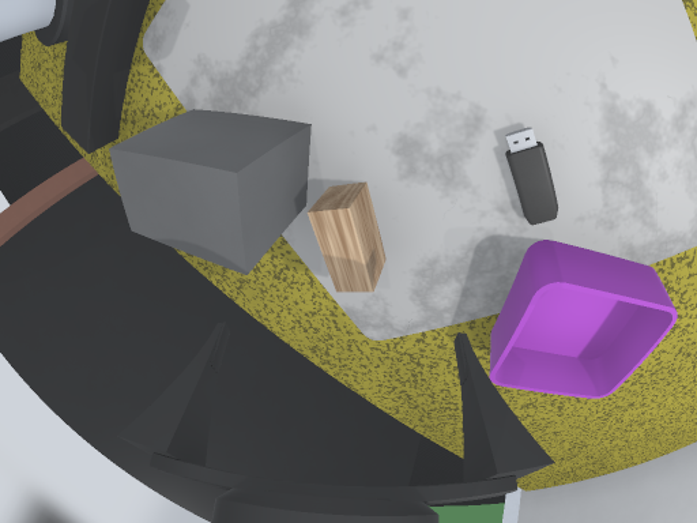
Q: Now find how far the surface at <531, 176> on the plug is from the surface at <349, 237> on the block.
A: The segment joining the surface at <349, 237> on the block and the surface at <531, 176> on the plug has a length of 3.9 in.
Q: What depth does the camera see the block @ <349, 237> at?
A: The z-distance from the camera to the block @ <349, 237> is 6.6 in.
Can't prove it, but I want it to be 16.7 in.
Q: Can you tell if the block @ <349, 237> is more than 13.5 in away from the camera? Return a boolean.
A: false
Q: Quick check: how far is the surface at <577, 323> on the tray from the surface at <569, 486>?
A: A straight line from the surface at <577, 323> on the tray to the surface at <569, 486> would be 18 in long.
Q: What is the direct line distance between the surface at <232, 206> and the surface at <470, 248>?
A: A straight line from the surface at <232, 206> to the surface at <470, 248> would be 5.3 in long.
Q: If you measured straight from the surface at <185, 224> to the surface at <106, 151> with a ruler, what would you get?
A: The Euclidean distance from the surface at <185, 224> to the surface at <106, 151> measures 7.8 in.
